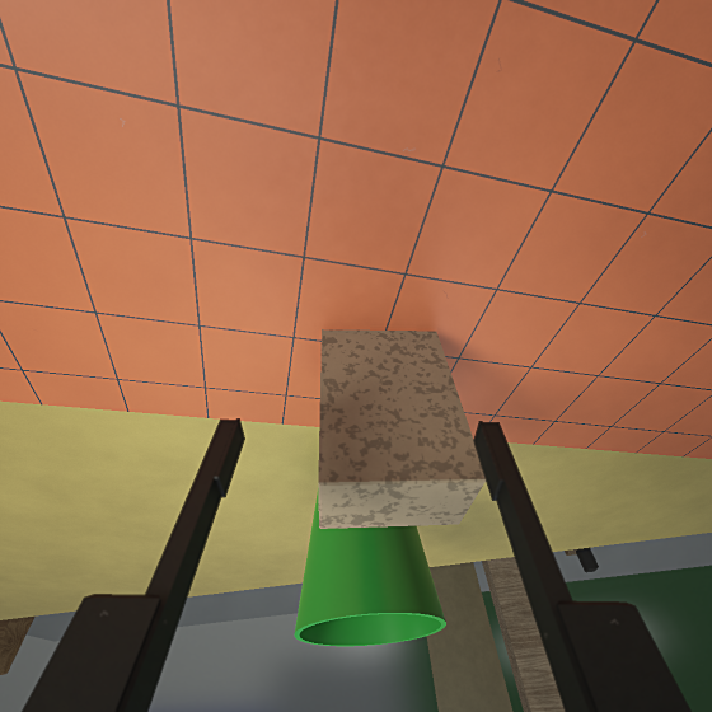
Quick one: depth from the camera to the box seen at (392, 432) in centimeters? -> 14.4cm
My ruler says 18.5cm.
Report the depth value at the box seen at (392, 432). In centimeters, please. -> 18.5cm
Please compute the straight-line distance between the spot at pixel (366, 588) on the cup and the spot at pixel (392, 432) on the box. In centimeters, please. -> 14.4cm
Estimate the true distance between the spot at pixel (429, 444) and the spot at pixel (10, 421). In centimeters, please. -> 33.3cm
